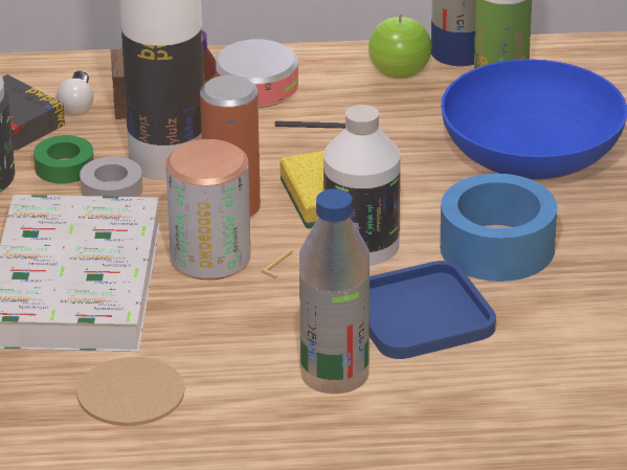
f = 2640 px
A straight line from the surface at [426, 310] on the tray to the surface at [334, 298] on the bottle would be 0.17 m long.
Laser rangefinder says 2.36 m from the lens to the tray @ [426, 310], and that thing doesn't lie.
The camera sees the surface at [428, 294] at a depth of 2.38 m.
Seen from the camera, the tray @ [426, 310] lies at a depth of 2.36 m.
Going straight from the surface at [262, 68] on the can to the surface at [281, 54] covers 0.03 m.
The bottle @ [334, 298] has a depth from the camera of 2.21 m.
